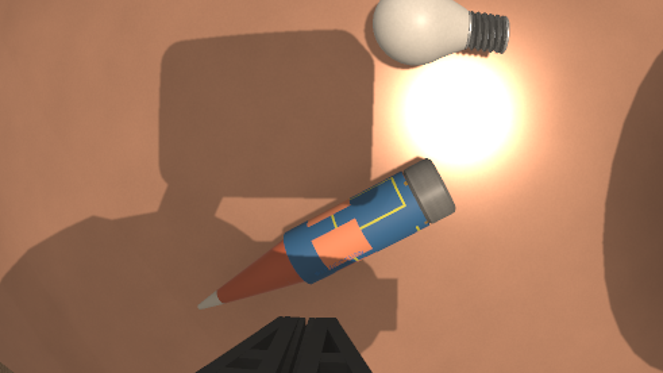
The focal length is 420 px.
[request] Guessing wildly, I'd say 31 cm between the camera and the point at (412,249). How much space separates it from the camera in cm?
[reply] ~13.4 cm
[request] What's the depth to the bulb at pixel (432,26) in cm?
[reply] ~10 cm
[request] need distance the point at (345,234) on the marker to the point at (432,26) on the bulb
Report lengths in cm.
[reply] ~6.2 cm
